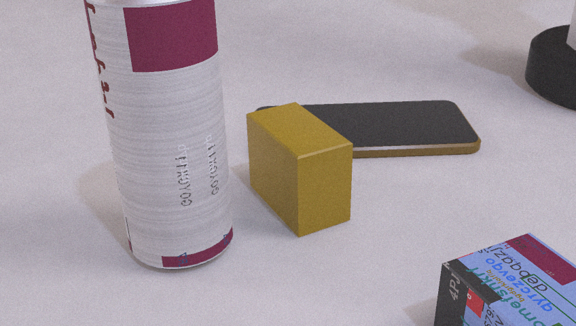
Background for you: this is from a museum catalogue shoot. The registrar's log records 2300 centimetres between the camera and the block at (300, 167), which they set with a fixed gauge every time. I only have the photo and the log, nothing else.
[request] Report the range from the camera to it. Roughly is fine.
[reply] That 2300 centimetres doesn't fit this picture. I'd estimate 29 centimetres.
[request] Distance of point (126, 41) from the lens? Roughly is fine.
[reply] 23 centimetres
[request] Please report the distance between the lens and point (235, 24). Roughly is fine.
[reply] 65 centimetres
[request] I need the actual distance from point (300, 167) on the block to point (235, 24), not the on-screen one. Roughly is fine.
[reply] 39 centimetres
